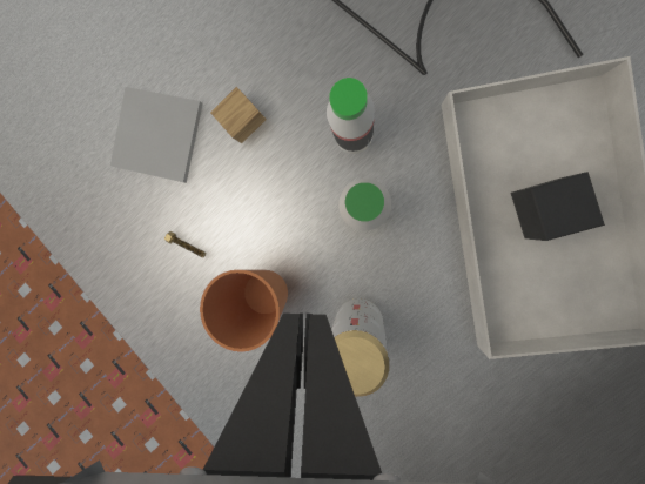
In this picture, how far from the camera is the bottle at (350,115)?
29 cm
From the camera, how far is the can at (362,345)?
29.1 cm
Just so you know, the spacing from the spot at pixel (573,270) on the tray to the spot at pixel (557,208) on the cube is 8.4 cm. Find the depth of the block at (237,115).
36.8 cm
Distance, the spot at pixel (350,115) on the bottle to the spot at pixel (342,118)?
1 cm
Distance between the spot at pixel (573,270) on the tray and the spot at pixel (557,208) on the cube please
8.4 cm
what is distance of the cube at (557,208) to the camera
31.6 cm
